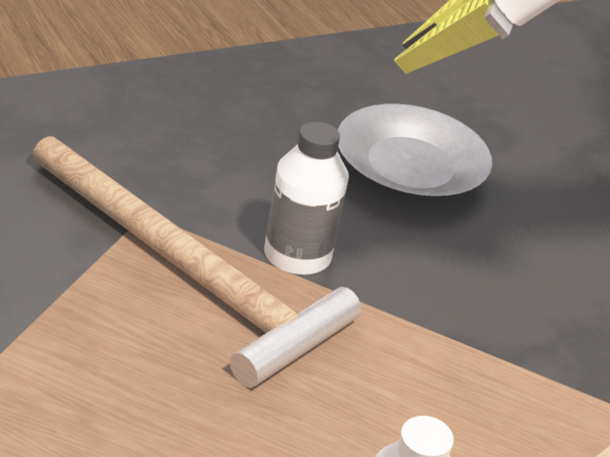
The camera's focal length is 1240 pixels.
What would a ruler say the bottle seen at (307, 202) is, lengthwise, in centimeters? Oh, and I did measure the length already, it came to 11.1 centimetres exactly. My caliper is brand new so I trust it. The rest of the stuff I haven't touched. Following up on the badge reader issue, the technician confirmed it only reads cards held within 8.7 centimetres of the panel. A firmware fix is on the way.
11.1 centimetres
